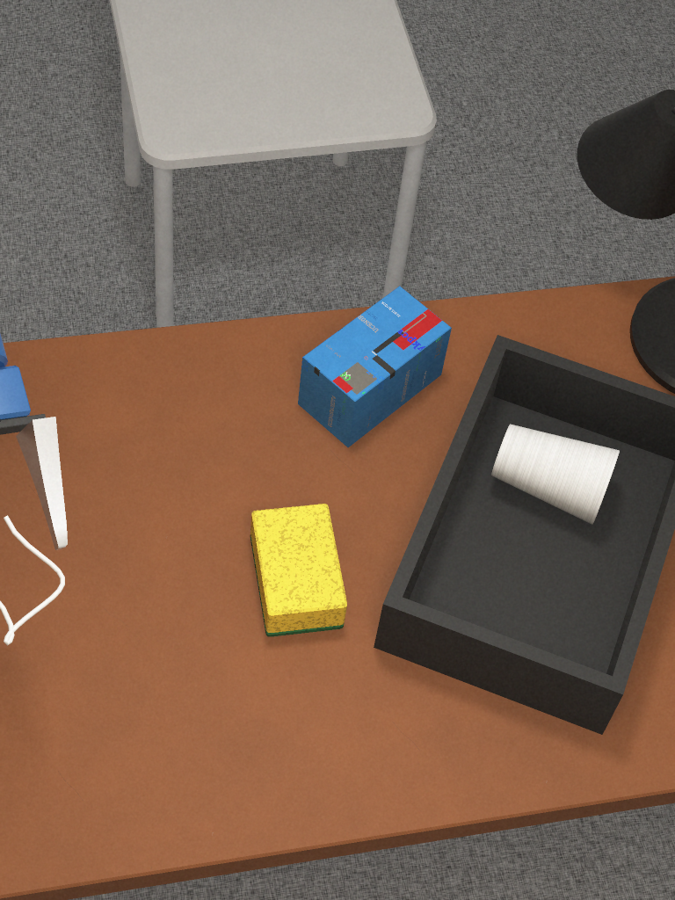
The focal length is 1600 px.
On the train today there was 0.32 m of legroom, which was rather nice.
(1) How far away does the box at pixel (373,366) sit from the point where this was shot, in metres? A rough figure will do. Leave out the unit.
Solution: 1.4
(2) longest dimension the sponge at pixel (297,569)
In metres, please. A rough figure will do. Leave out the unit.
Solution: 0.1
